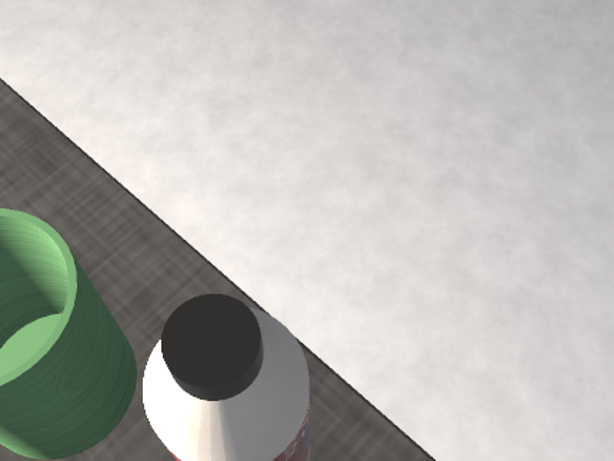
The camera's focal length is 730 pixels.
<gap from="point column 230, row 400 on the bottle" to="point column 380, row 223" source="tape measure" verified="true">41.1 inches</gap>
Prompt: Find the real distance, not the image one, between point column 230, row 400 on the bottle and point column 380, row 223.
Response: 41.1 inches

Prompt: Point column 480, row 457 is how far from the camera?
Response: roughly 40.9 inches

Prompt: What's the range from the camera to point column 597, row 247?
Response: roughly 47.4 inches

